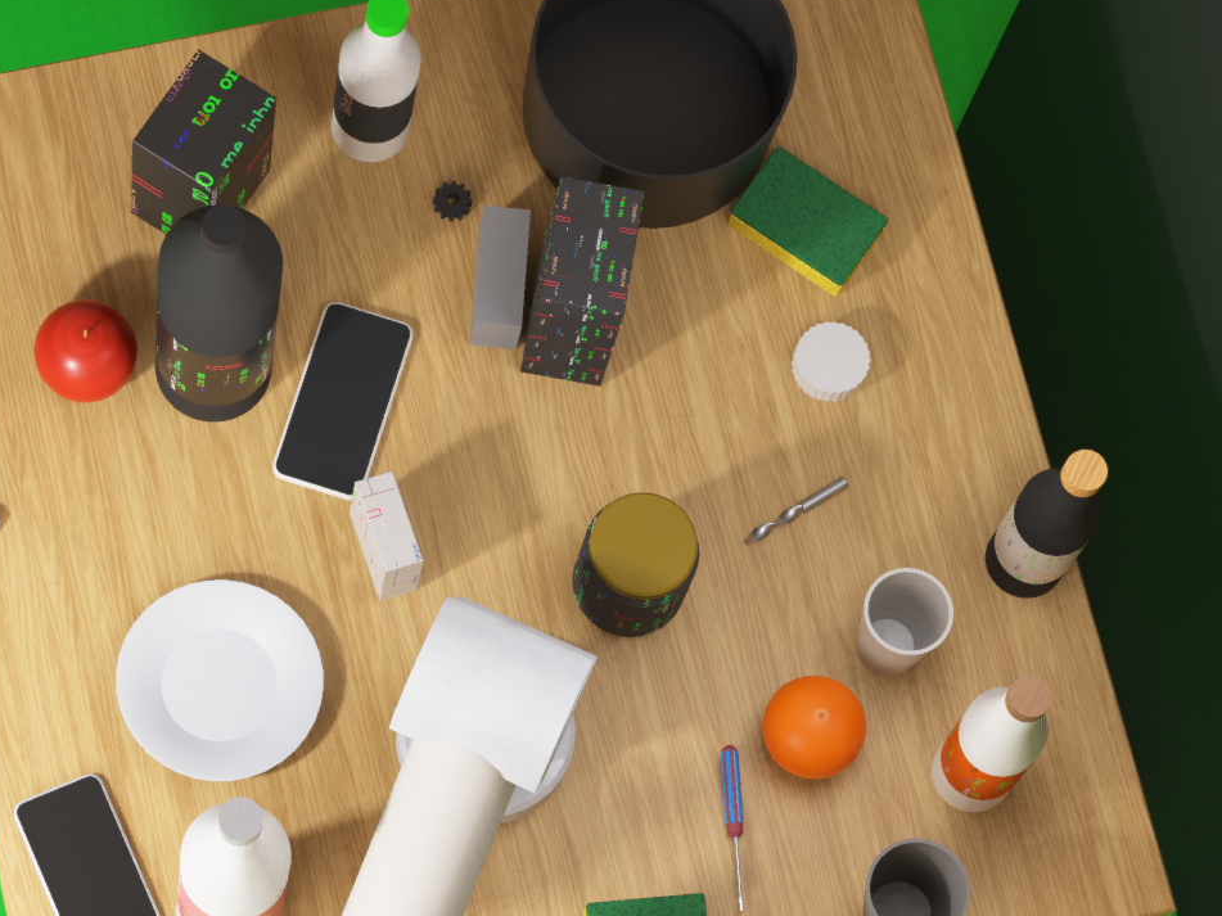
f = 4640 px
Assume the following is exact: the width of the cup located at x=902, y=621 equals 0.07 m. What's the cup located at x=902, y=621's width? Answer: 0.07 m
